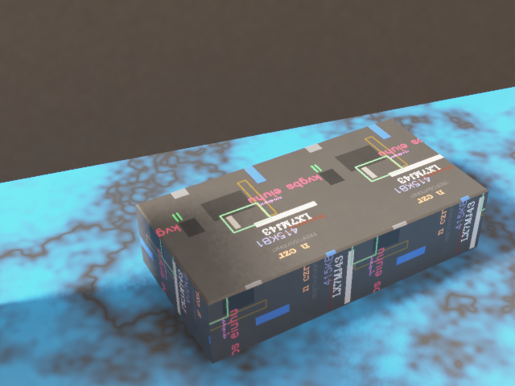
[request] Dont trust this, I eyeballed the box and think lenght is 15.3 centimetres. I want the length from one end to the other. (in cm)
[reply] 13.7
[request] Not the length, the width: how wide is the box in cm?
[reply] 7.4
